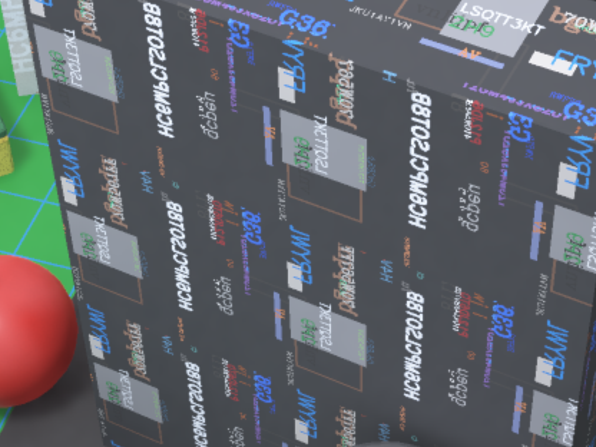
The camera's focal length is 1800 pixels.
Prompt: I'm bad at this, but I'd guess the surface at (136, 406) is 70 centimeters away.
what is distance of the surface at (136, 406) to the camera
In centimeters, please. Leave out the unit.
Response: 77.3

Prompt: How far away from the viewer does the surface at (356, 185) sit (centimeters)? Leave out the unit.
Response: 59.8

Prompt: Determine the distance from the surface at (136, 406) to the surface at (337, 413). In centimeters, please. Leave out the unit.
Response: 11

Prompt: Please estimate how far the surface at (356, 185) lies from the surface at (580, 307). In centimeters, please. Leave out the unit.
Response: 8.3

